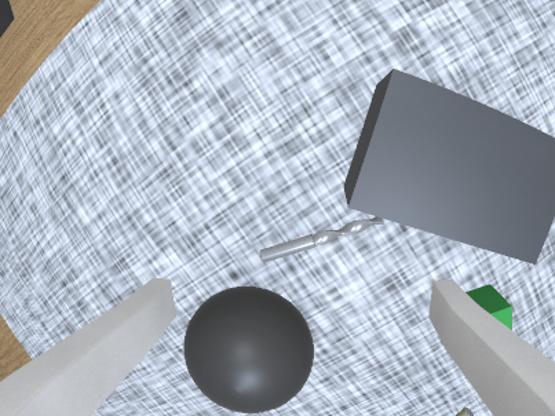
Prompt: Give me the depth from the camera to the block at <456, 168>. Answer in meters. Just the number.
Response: 0.121

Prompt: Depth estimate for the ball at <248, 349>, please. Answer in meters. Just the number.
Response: 0.14

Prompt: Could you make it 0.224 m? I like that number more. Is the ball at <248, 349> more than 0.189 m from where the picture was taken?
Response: No.

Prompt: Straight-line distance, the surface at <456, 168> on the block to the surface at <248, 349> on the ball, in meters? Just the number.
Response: 0.112

